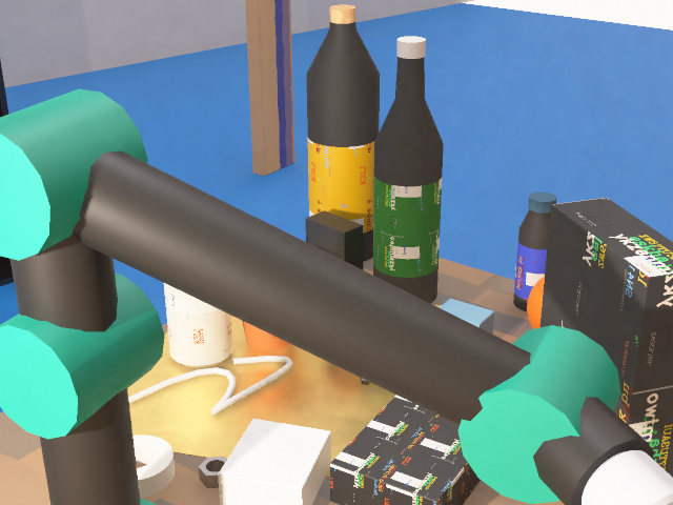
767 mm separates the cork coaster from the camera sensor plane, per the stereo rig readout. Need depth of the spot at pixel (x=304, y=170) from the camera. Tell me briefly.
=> 3261 mm.
